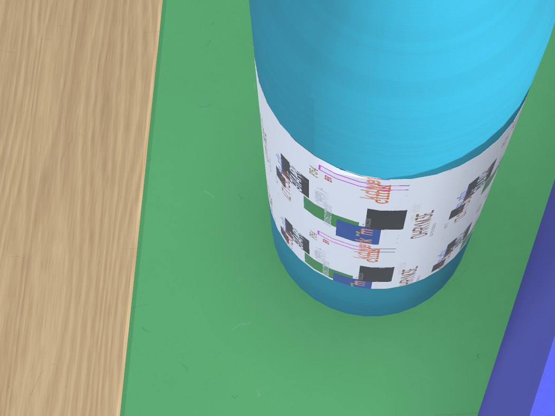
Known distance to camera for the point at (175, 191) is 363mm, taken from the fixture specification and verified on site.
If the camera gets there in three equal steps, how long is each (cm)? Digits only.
12.1
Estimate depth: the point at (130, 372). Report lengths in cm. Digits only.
34.6
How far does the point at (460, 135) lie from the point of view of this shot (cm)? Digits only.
22.8
